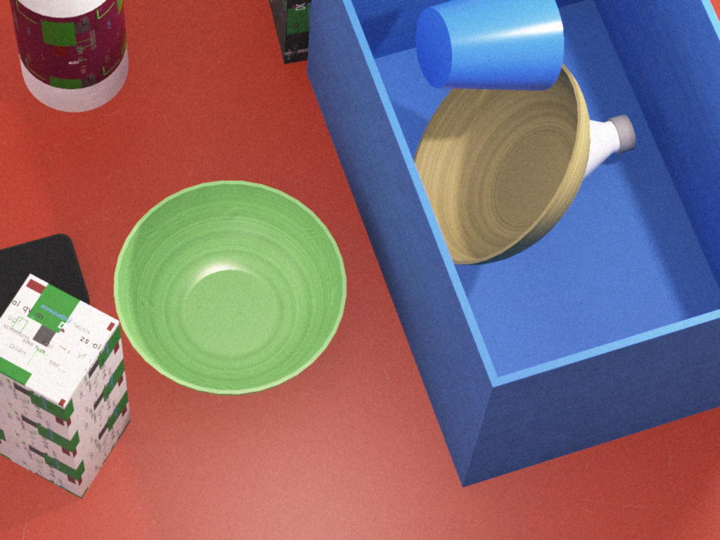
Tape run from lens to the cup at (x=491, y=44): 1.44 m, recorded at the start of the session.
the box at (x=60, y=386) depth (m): 1.35
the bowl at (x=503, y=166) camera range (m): 1.55
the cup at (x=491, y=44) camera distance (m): 1.44
